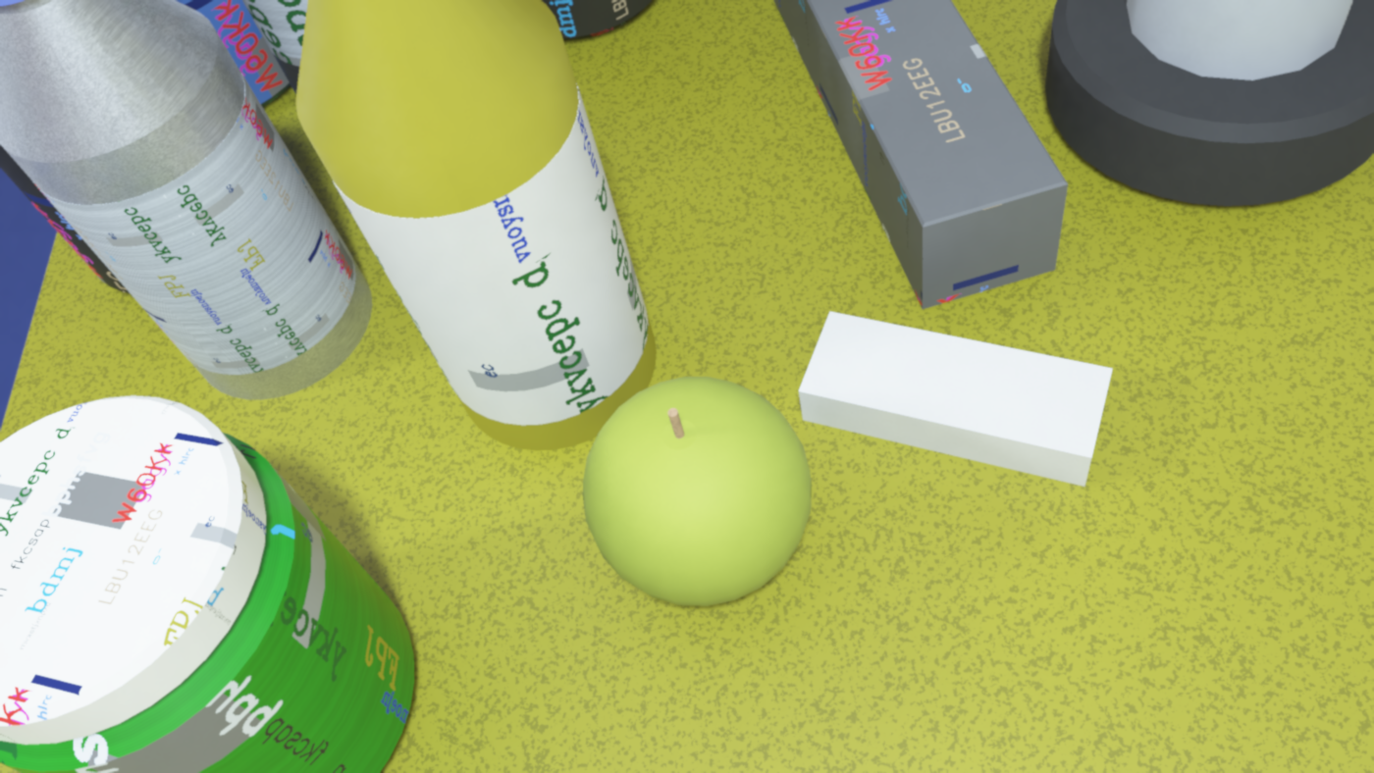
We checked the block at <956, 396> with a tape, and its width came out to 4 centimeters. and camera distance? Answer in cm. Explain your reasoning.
True size = 4.0 cm, as given
Edges: (938, 452), (965, 338)
Size in pixels = sqrt((965 - 938)**2 + (452 - 338)**2) = 117 px
Focal length ~ 1160 px
Depth = focal length * true size / size in pixels = 1160 * 4.0 / 117 = 39.7 cm
